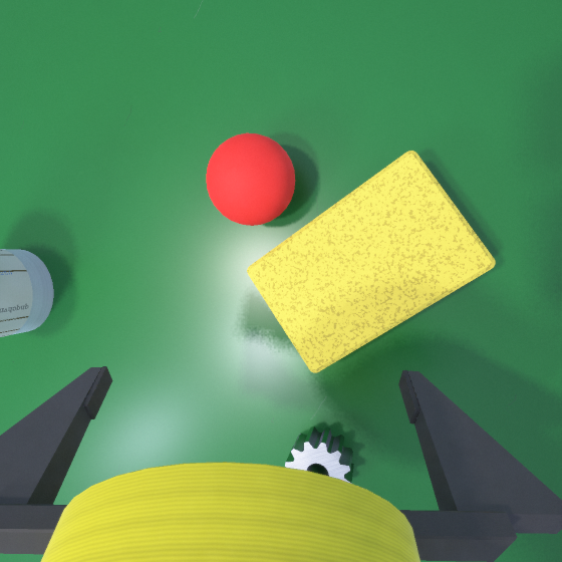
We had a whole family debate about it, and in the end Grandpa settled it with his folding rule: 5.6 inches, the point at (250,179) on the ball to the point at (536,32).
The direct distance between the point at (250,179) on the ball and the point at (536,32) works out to 5.6 inches.
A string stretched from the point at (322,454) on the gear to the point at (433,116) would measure 6.7 inches.
